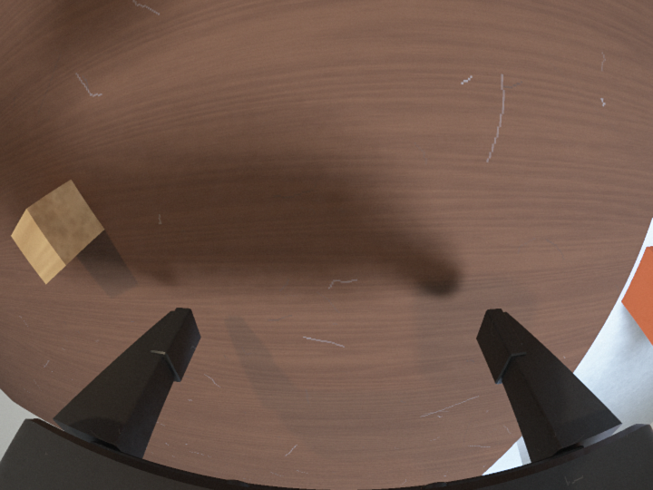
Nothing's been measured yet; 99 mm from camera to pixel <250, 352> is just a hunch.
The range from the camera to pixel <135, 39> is 71 mm.
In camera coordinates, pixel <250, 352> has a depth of 144 mm.
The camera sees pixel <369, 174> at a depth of 93 mm.
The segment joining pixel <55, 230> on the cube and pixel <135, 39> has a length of 75 mm.
